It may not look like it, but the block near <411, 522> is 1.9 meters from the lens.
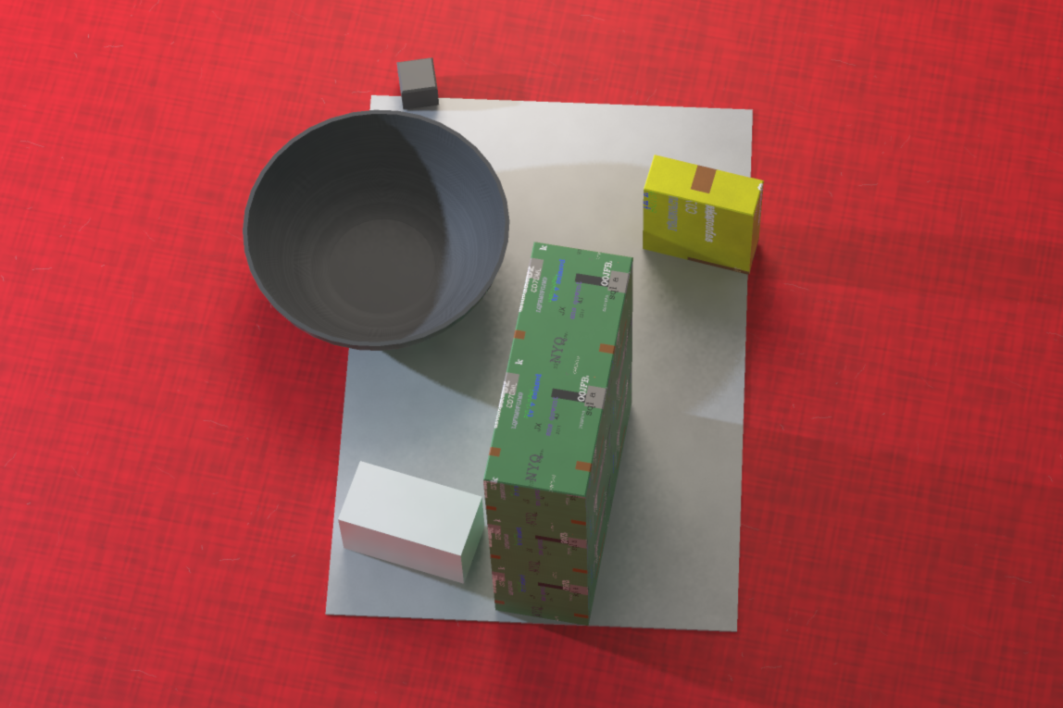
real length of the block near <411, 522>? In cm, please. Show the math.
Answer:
Distance = 190.0 cm (your figure)
Opposite edges: (345, 502), (478, 541)
Size in the image = √((478 - 345)² + (541 - 502)²) = 139 px
Focal length ≈ 3270 px
Real size = distance × size in the image / focal length = 190.0 × 139 / 3270 = 8.1 cm
